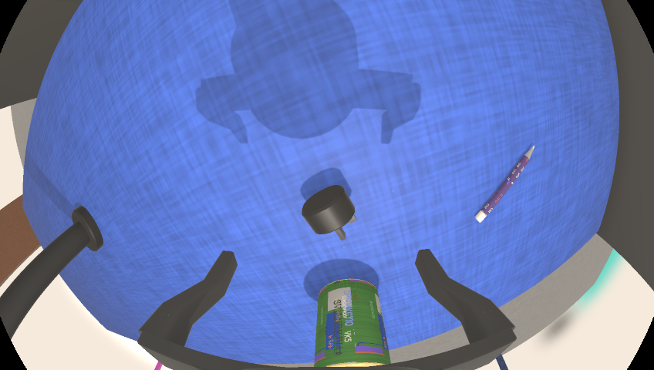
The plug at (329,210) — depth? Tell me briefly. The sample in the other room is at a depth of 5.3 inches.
6.2 inches from the camera.
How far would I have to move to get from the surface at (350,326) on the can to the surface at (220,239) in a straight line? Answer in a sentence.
The distance is about 6.4 inches.
